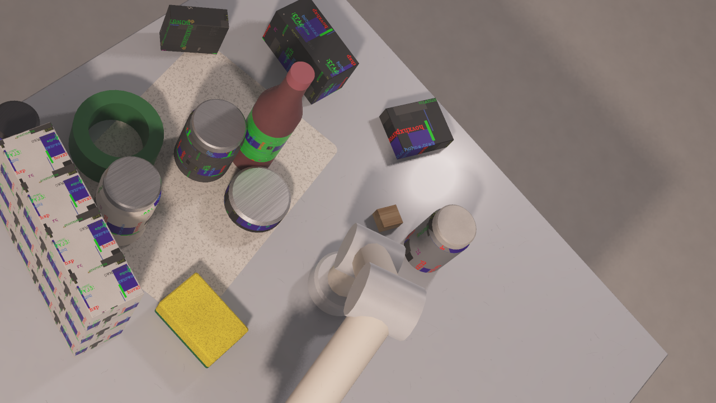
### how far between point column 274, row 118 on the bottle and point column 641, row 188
6.1 ft.

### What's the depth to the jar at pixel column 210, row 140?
4.1 ft.

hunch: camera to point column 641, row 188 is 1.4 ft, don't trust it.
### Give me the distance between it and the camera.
9.4 ft.

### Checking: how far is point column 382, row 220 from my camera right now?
4.6 ft.

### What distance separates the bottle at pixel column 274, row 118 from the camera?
4.1 ft.

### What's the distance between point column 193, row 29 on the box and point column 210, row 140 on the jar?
0.6 ft.

